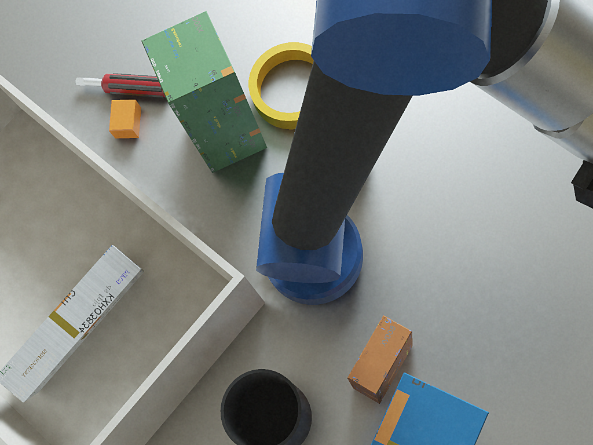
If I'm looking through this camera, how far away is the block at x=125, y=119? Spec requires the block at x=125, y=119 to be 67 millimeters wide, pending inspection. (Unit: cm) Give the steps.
Real span ≈ 3.2 cm
Edge pixels: (110, 117), (139, 120)
Span in pixels = sqrt((139 - 110)^2 + (120 - 117)^2) = 29 px
Focal length ≈ 890 px
Distance = focal length * real span / span in pixels = 890 * 3.2 / 29 = 98.2 cm
